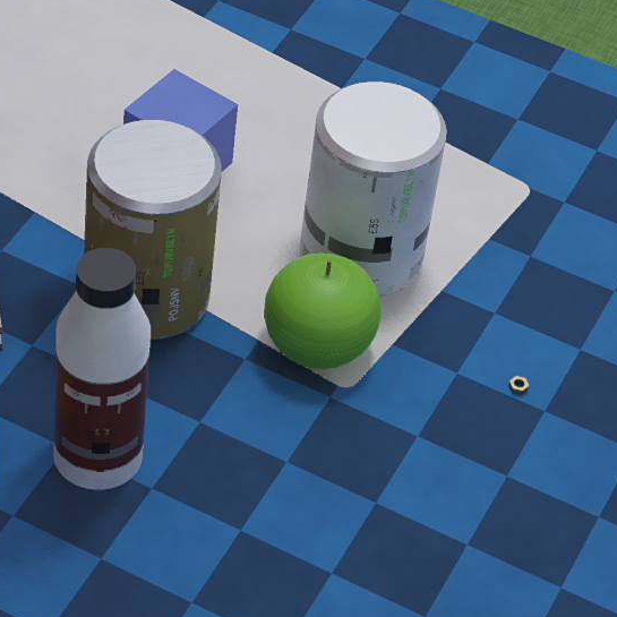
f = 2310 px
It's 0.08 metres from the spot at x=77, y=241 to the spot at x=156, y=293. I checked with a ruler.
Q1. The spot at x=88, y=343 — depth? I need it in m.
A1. Depth: 0.914 metres.

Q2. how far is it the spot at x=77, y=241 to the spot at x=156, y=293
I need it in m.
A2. Straight line: 0.08 metres.

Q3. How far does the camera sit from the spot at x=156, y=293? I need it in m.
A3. It's 1.009 metres away.

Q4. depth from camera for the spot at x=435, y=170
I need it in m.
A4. The camera is 1.021 metres from the spot at x=435, y=170.

